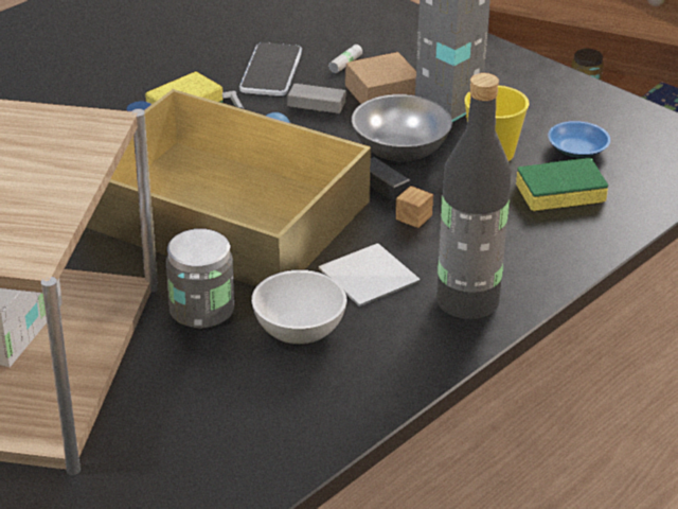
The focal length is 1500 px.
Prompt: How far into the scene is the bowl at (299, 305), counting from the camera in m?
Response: About 1.78 metres

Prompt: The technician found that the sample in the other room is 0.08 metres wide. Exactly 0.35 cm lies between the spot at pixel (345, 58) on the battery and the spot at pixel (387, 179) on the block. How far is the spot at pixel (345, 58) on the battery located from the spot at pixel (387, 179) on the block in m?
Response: About 0.35 metres, going by the photo. Is 0.35 cm a typo?

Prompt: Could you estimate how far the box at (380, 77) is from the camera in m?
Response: About 2.16 metres

